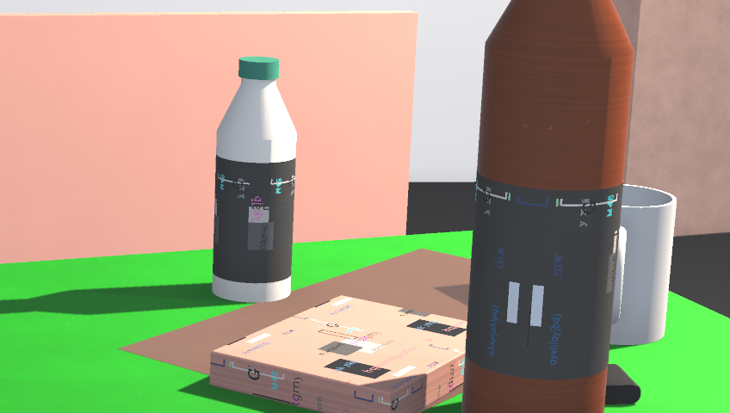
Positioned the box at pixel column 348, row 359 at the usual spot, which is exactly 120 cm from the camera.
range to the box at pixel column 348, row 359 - 120 cm
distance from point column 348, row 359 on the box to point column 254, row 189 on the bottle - 24.3 cm
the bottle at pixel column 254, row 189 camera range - 139.5 cm
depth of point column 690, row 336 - 138.2 cm
